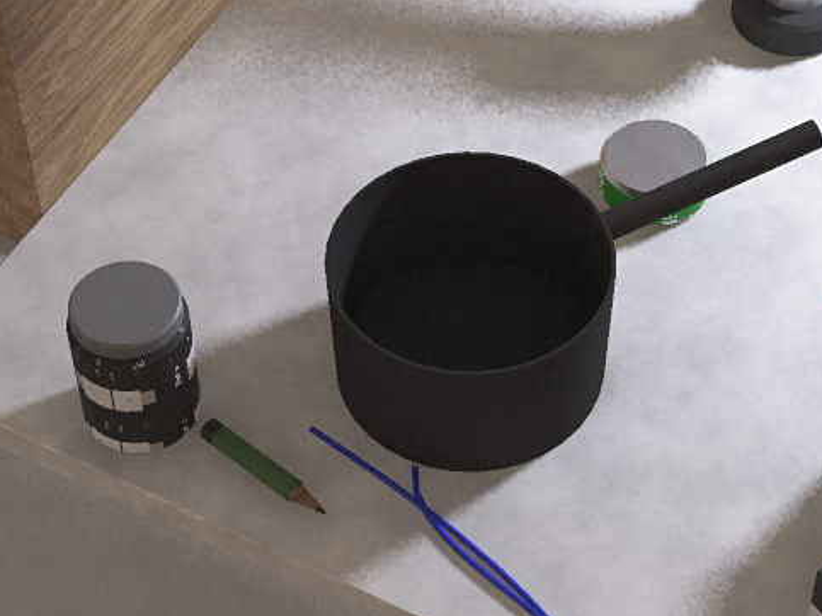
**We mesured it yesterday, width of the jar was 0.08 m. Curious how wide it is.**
0.08 m

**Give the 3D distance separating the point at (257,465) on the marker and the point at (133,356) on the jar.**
0.12 m

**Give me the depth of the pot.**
1.73 m

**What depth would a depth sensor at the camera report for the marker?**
1.61 m

